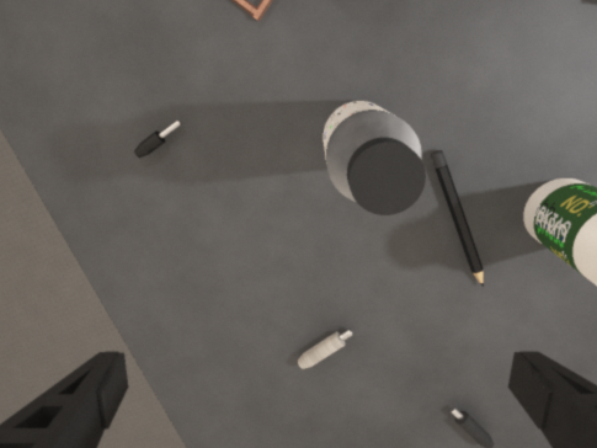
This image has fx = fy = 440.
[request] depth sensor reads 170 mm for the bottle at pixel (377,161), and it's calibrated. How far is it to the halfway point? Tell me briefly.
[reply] That would be 85 mm.
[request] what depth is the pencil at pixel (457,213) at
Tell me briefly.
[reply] That's 304 mm.
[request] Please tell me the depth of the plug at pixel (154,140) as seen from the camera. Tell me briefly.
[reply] It's 291 mm away.
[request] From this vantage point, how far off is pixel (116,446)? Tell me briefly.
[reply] It's 1589 mm away.
